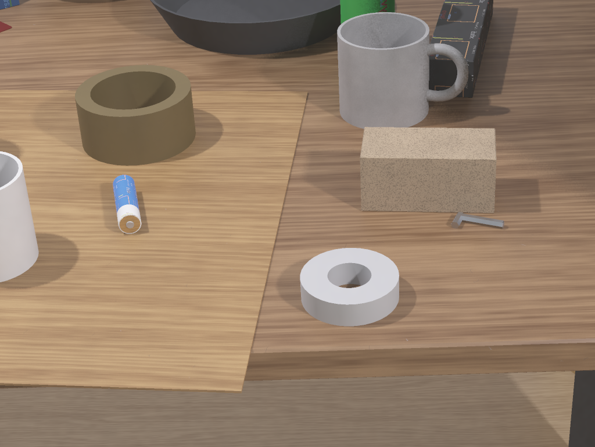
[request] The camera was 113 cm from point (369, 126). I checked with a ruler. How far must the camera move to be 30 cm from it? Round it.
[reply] 83 cm
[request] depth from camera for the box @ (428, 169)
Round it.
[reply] 99 cm
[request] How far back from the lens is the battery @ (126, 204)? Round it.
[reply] 100 cm
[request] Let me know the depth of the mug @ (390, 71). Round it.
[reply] 110 cm
